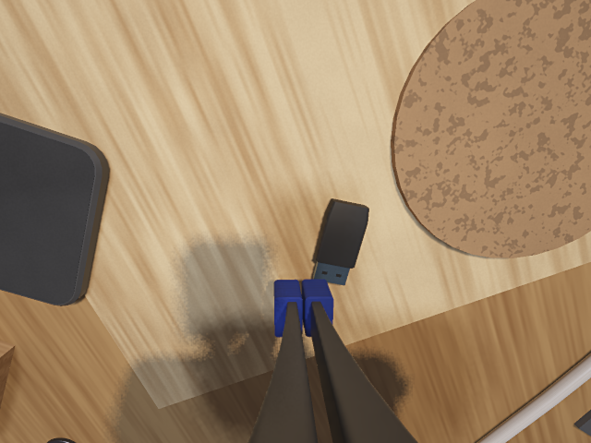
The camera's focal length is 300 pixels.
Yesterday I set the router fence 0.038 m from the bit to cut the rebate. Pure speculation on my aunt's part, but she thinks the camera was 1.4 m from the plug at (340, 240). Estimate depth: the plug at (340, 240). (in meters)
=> 0.126 m
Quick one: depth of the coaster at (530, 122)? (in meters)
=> 0.122 m
